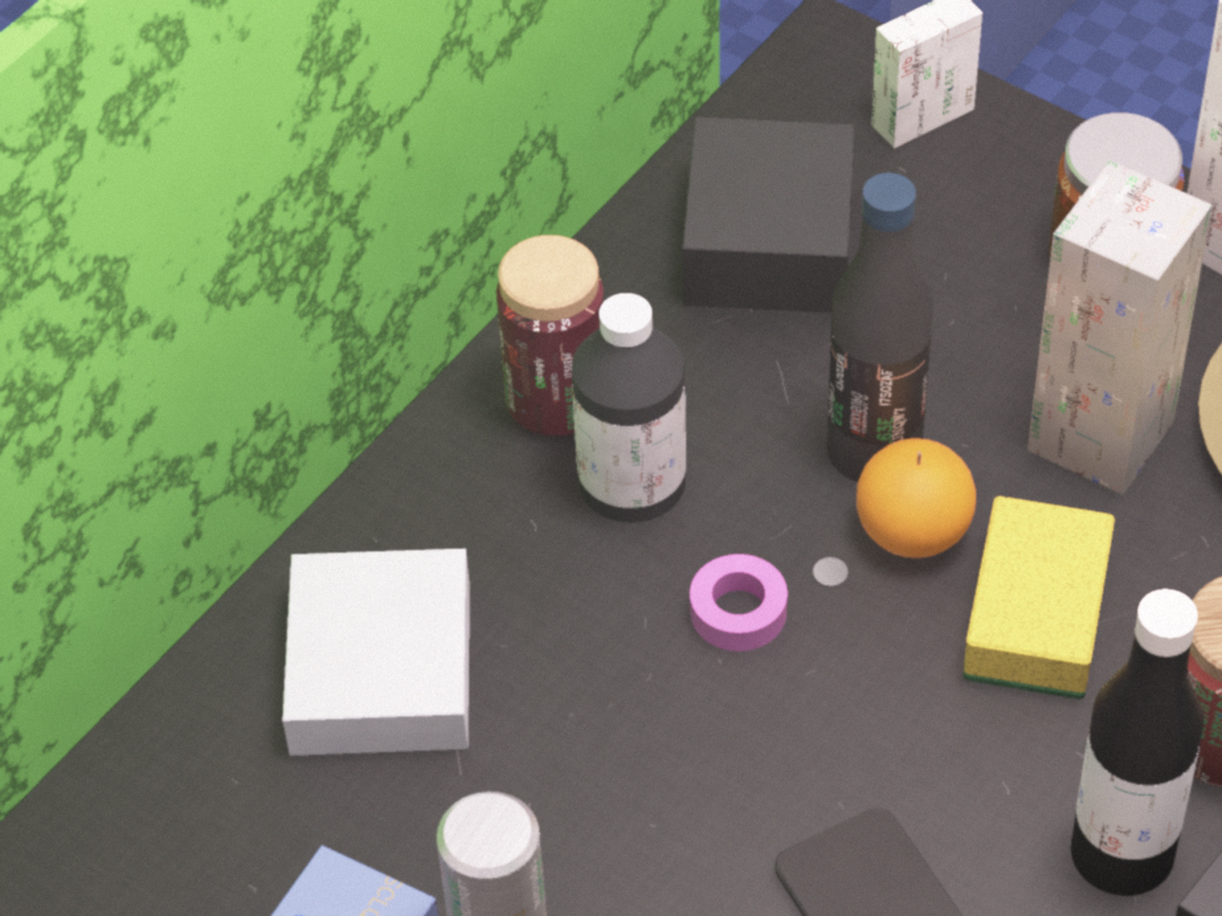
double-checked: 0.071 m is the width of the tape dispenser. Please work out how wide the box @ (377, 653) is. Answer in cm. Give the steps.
Distance ≈ 180.7 cm
Edge pixels: (286, 652), (468, 652)
Apparent span = 468 - 286 = 182 px
Focal length ≈ 3120 px
Physical span = distance × apparent span / focal length = 180.7 × 182 / 3120 = 10.5 cm
